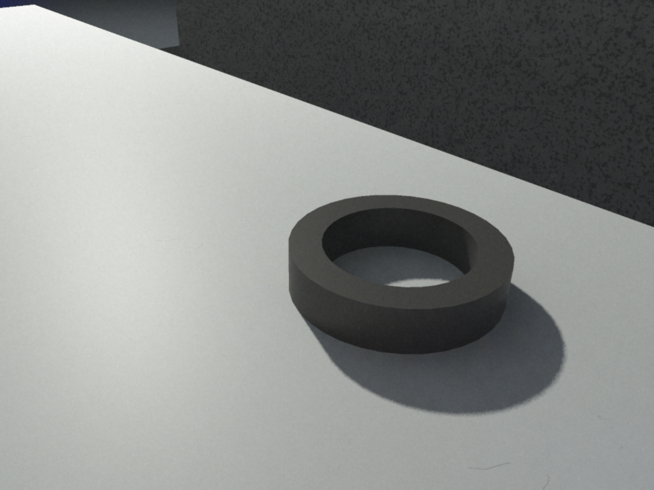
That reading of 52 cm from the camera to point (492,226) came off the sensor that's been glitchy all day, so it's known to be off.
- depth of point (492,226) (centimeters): 32.2
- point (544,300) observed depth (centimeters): 30.8
